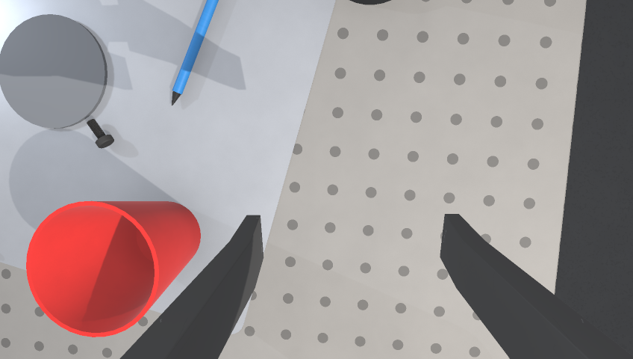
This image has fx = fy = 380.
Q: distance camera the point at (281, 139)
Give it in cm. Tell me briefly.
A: It's 35 centimetres away.
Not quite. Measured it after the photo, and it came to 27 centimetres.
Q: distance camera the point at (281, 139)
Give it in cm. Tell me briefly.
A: The stated value is 27 centimetres.
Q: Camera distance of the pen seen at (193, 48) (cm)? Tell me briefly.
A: The depth is 26 centimetres.
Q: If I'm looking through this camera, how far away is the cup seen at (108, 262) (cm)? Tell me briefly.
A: It's 25 centimetres away.
